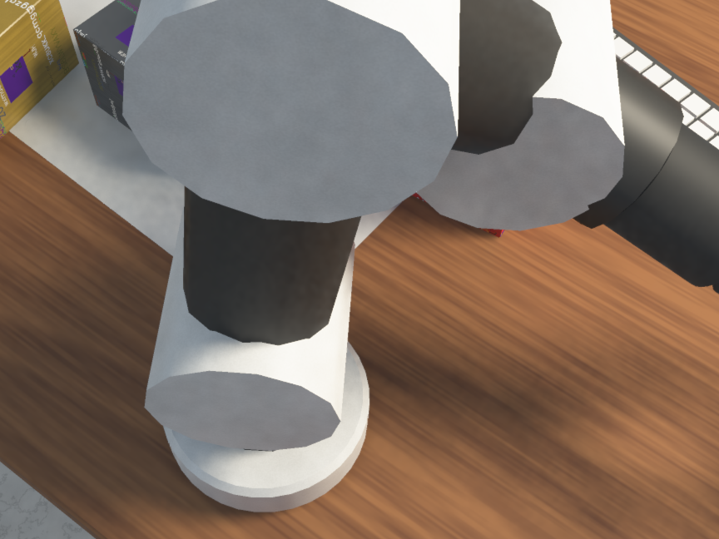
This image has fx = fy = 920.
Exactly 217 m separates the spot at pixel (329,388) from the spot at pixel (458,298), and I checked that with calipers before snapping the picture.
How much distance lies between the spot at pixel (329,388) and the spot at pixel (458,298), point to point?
I think there's been a mix-up: it looks like 217 millimetres, not 217 m.
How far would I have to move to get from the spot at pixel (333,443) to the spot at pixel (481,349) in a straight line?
130 millimetres
